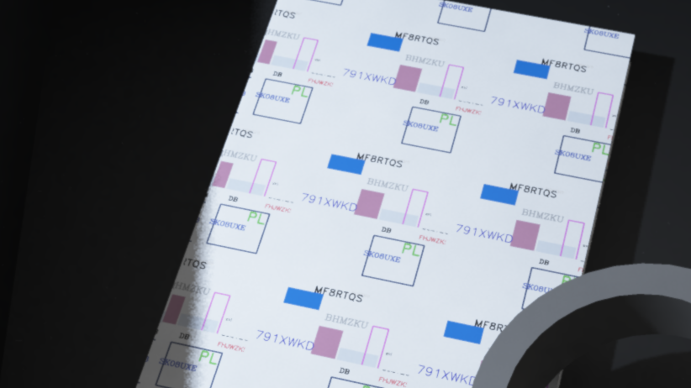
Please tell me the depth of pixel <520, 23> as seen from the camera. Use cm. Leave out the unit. 62
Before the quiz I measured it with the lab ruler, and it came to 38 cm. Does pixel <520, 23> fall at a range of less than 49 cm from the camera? Yep
